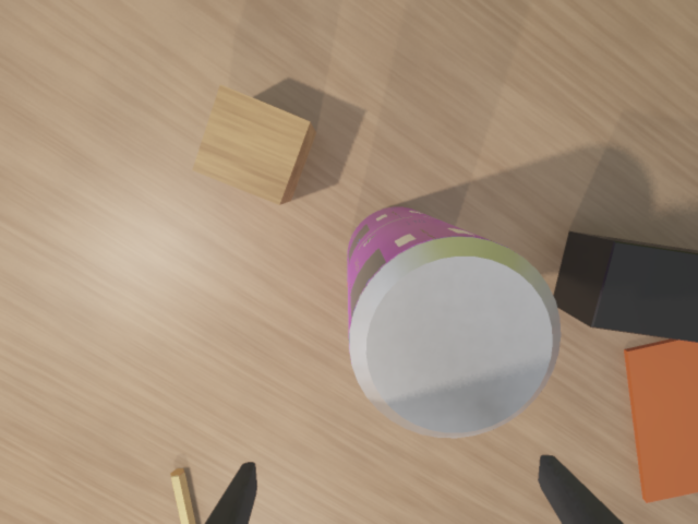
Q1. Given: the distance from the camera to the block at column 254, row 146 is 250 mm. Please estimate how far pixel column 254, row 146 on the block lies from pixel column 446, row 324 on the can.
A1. 167 mm

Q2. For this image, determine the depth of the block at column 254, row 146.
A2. 250 mm

